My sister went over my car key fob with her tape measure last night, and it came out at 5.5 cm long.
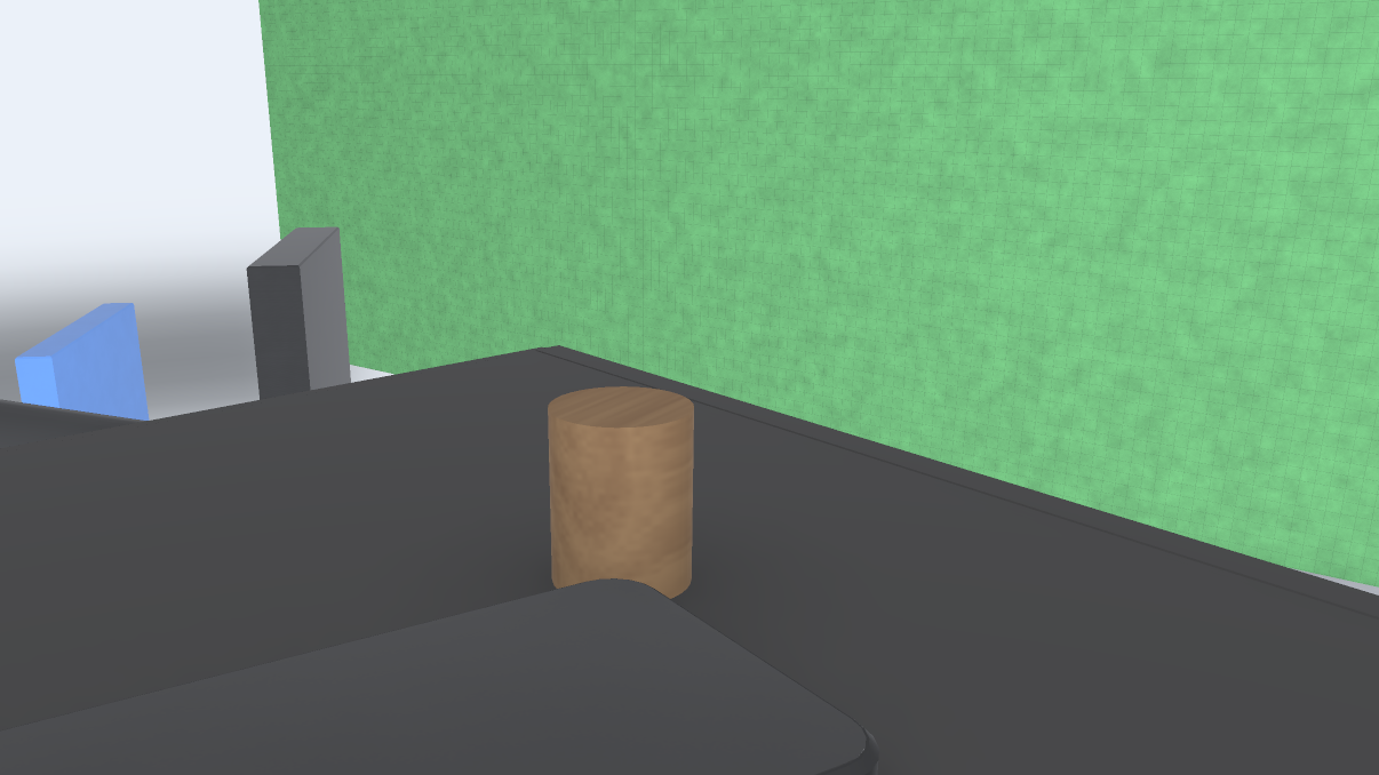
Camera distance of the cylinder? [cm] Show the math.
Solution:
True size: about 3.9 cm
Edges: (620, 386), (620, 577)
Size in pixels = 577 - 386 = 191 px
Focal length: about 1230 px
Distance = focal length * true size / size in pixels = 1230 * 3.9 / 191 = 25.1 cm
